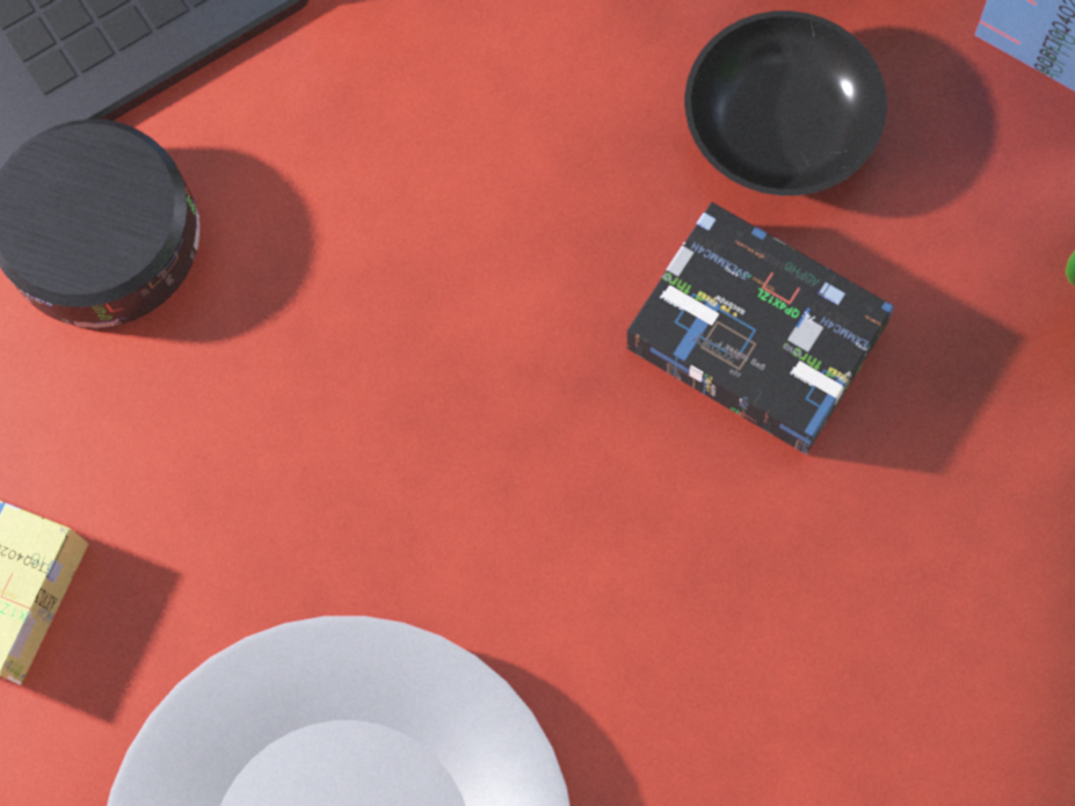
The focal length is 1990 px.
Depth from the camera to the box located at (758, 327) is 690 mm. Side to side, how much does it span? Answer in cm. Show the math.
Distance ≈ 69.0 cm, as given
Edge pixels: (665, 271), (851, 381)
Apparent span = √((851 - 665)² + (381 - 271)²) = 216 px
Actual span = distance × apparent span / focal length = 69.0 × 216 / 1990 = 7.5 cm
